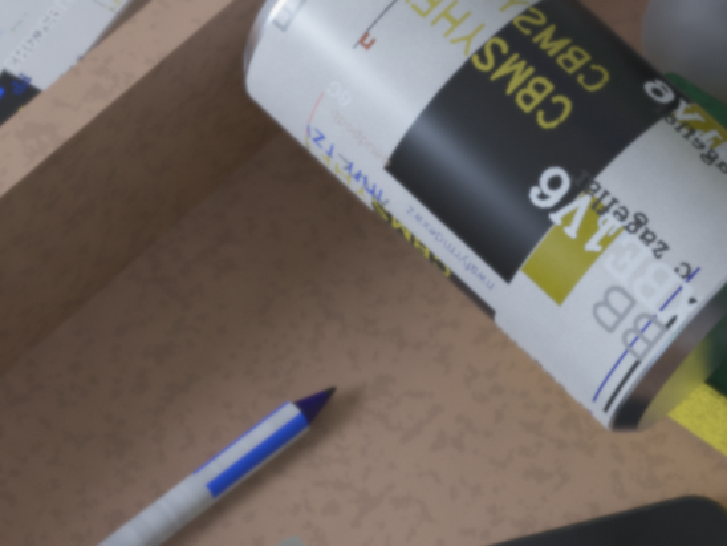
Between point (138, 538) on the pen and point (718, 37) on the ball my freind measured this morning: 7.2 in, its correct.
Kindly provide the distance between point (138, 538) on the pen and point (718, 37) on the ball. 7.2 in
